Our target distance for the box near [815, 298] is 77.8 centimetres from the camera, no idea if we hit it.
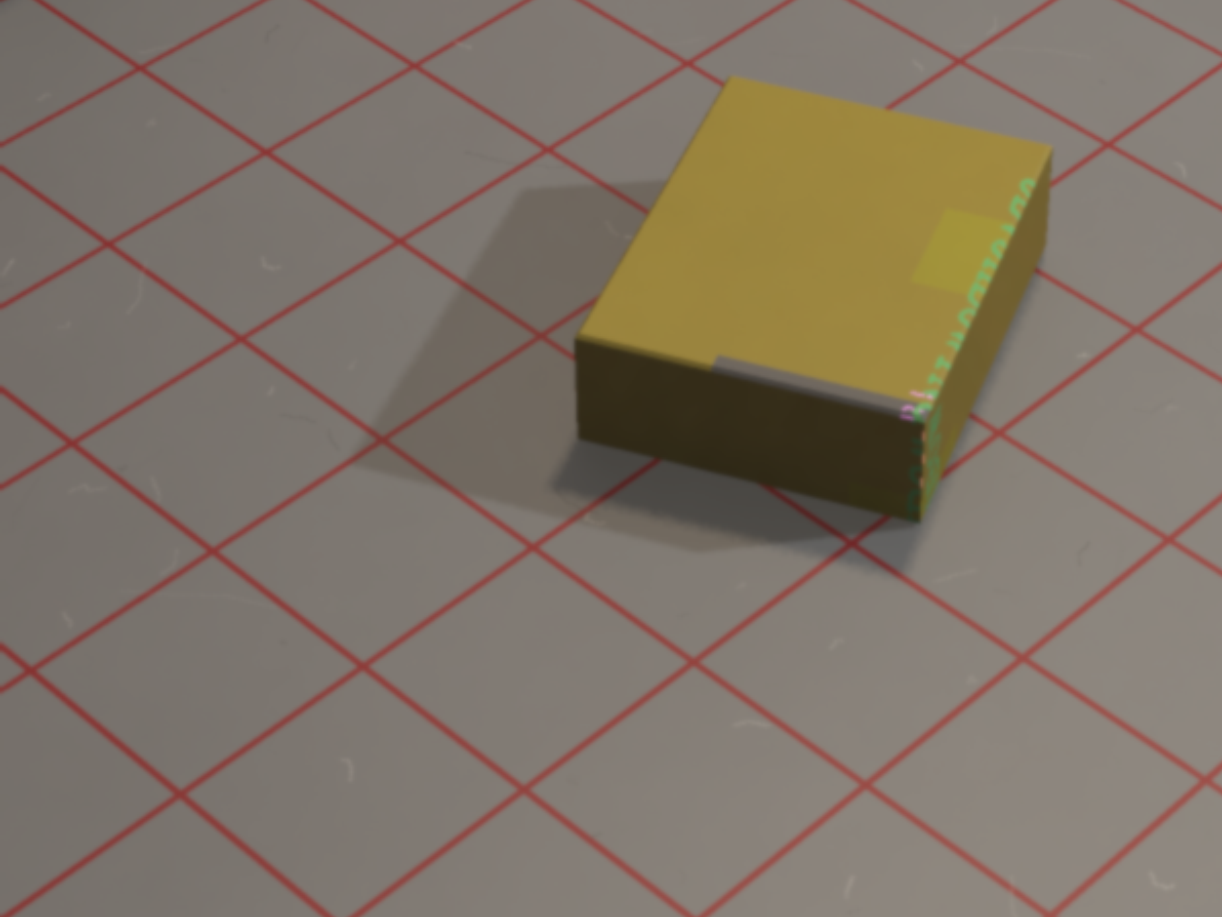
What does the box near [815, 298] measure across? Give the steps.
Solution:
Distance ≈ 74.6 cm
Opposite edges: (629, 245), (1001, 339)
Size in pixels = √((1001 − 629)² + (339 − 245)²) = 384 px
Focal length ≈ 3720 px
Actual size = distance × size in pixels ÷ focal length = 74.6 × 384 ÷ 3720 = 7.7 cm
